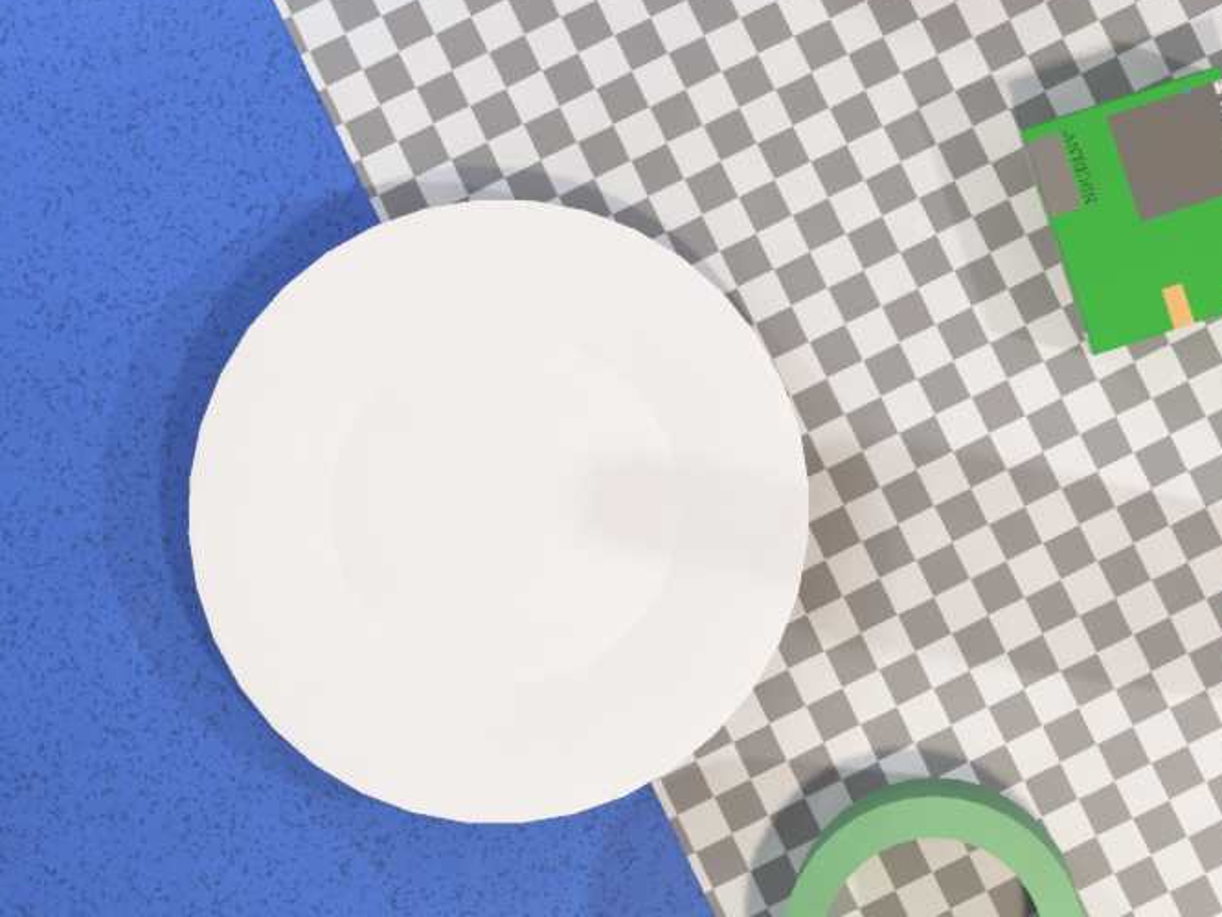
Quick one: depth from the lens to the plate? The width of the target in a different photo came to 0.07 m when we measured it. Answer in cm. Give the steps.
Real size ~ 21.7 cm
Opposite edges: (190, 511), (807, 511)
Apparent size = 807 - 190 = 617 px
Focal length ~ 3090 px
Distance from the camera = focal length * real size / apparent size = 3090 * 21.7 / 617 = 108.7 cm
